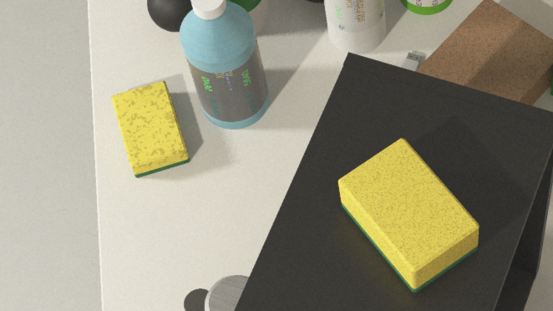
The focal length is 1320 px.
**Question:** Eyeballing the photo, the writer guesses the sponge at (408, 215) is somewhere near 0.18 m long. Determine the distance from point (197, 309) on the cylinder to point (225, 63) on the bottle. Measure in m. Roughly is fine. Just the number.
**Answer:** 0.23

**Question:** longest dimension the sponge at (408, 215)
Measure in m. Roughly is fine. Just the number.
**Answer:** 0.1

